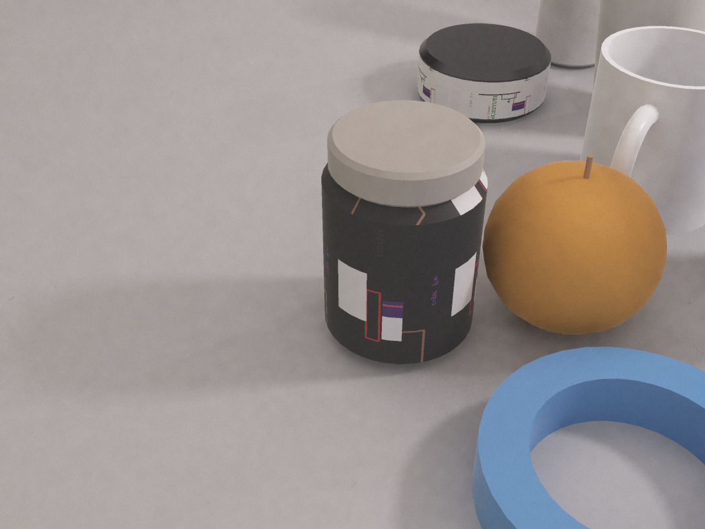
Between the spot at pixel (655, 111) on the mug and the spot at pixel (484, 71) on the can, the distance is 14 centimeters.
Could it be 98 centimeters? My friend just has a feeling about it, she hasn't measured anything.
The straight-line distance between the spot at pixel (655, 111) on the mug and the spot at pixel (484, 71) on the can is 14 centimeters.
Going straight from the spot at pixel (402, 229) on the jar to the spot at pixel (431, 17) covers 41 centimeters.
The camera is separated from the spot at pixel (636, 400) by 33 centimeters.
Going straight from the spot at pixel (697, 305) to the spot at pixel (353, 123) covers 19 centimeters.
